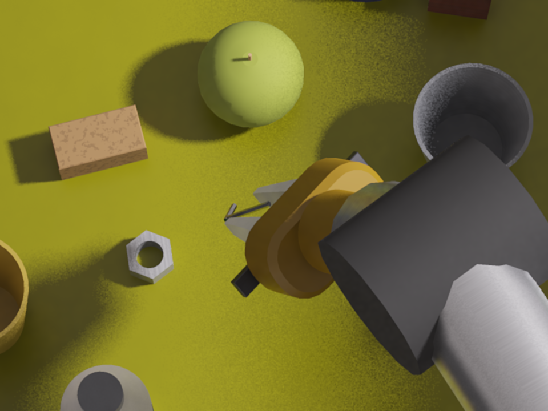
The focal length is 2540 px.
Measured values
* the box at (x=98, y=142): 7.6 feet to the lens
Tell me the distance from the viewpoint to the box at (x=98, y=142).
The distance from the camera to the box at (x=98, y=142) is 7.6 feet.
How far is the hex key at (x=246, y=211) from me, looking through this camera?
The scene depth at the hex key at (x=246, y=211) is 7.2 feet.
